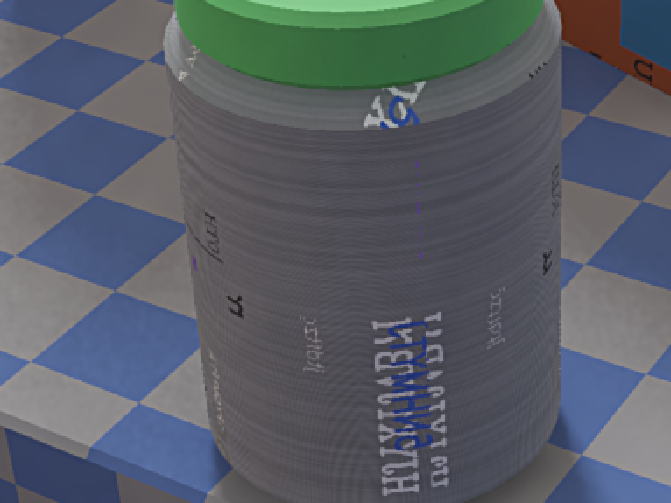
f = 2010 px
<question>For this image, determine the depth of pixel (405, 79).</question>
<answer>Along the camera's viewing axis, pixel (405, 79) is 338 mm out.</answer>
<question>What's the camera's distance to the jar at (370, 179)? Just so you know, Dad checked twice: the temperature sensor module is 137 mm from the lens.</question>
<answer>Seen from the camera, the jar at (370, 179) lies at a depth of 345 mm.</answer>
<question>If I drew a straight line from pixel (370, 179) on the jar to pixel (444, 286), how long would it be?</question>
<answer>The direct distance between pixel (370, 179) on the jar and pixel (444, 286) works out to 28 mm.</answer>
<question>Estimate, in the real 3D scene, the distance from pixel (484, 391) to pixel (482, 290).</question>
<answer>The straight-line distance between pixel (484, 391) and pixel (482, 290) is 24 mm.</answer>
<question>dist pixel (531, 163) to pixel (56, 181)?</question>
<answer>The Euclidean distance from pixel (531, 163) to pixel (56, 181) measures 181 mm.</answer>
